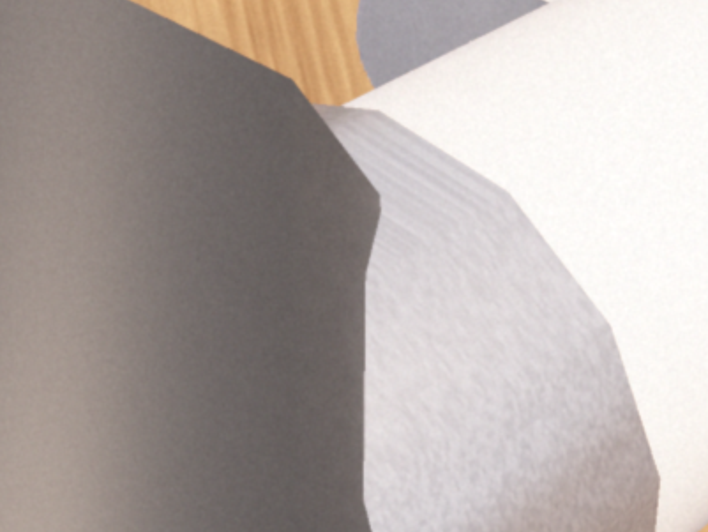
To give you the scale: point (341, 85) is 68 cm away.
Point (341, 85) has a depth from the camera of 68 cm.
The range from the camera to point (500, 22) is 32 cm.
